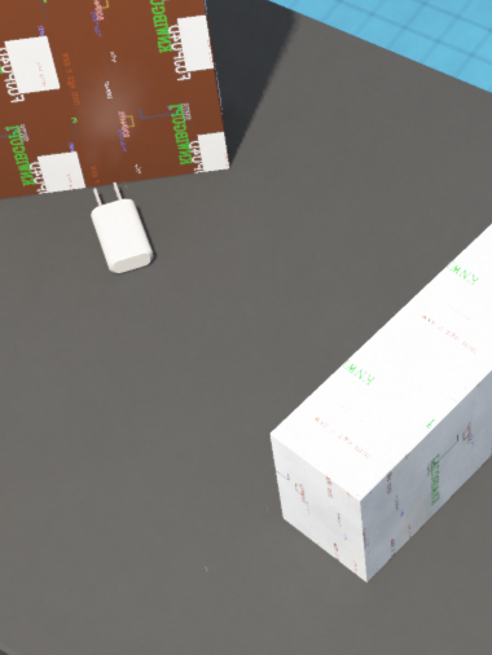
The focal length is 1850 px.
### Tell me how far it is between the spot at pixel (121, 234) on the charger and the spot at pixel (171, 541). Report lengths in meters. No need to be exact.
The Euclidean distance from the spot at pixel (121, 234) on the charger to the spot at pixel (171, 541) measures 0.21m.

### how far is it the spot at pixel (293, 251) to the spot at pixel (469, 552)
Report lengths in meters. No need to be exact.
Measured point to point, the spot at pixel (293, 251) and the spot at pixel (469, 552) are 0.23m apart.

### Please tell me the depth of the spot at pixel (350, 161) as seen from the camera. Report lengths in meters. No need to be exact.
The spot at pixel (350, 161) is at a depth of 1.15m.

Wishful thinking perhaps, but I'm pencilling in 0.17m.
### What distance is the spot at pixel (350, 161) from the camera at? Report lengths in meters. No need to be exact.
The spot at pixel (350, 161) has a depth from the camera of 1.15m.

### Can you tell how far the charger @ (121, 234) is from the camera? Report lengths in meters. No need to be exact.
Measured from the camera, the charger @ (121, 234) is 1.11m away.

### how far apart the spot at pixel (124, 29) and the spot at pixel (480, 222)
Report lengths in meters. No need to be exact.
A straight line from the spot at pixel (124, 29) to the spot at pixel (480, 222) would be 0.24m long.

